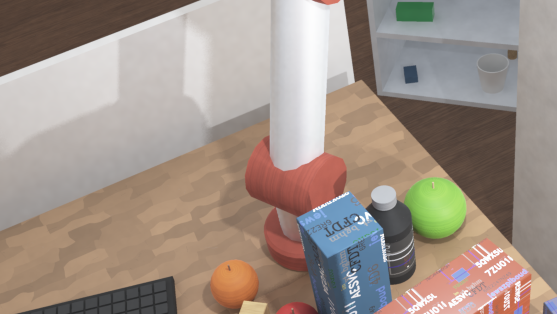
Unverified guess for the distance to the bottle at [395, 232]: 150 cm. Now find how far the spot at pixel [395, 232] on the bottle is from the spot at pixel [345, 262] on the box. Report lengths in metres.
0.136

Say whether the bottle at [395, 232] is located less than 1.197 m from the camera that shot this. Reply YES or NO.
YES.

